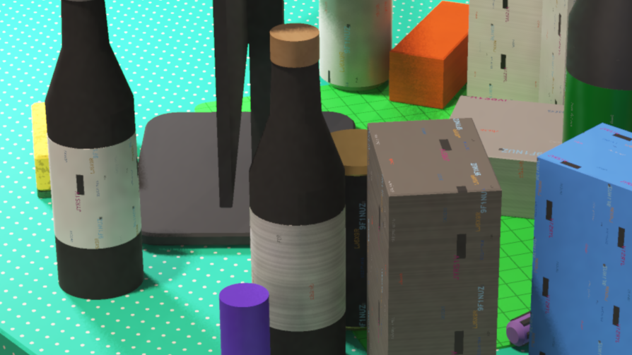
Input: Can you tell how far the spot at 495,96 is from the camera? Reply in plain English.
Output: About 1658 mm.
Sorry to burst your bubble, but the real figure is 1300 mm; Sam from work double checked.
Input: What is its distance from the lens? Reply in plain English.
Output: You said it's 1300 mm.
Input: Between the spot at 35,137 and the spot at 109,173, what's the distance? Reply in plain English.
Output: 167 mm
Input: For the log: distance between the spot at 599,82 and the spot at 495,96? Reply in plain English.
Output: I get 265 mm.
